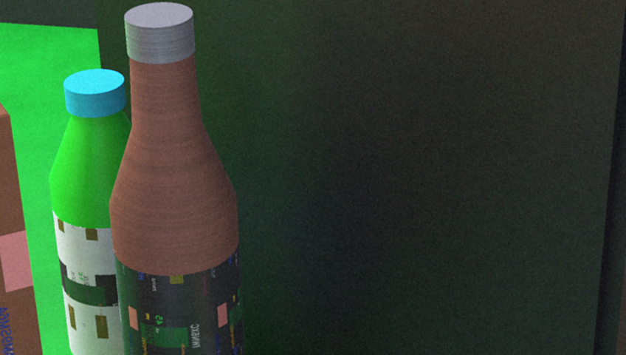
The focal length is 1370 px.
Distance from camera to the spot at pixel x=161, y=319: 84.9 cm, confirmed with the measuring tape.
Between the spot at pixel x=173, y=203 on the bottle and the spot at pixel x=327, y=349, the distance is 16.9 cm.
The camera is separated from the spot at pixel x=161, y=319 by 84.9 cm.
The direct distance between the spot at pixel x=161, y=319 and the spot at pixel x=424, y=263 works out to 17.2 cm.
